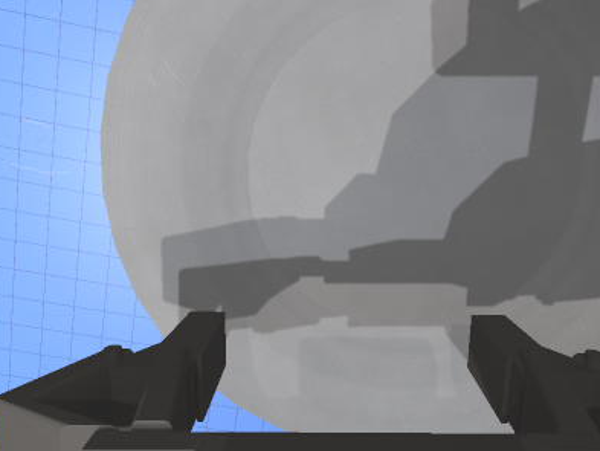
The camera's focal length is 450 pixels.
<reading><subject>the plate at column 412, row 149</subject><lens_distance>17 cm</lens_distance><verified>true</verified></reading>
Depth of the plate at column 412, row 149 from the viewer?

17 cm

